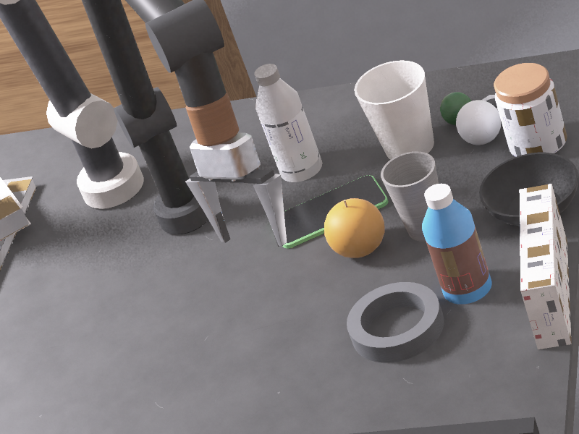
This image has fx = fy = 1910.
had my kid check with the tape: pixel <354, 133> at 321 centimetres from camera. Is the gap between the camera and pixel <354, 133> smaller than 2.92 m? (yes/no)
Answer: no
